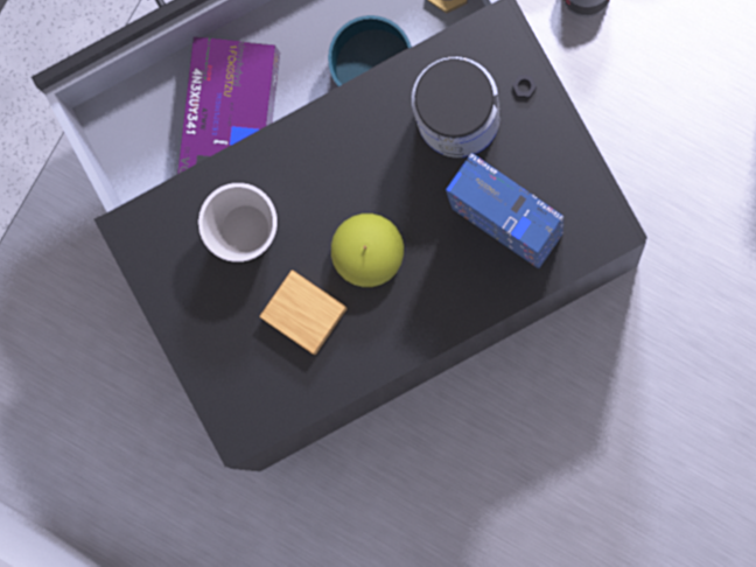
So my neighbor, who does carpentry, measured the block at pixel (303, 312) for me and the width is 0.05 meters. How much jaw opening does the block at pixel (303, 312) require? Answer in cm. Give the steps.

Physical size = 5.0 cm (from the question)
Answer: 5.0 cm
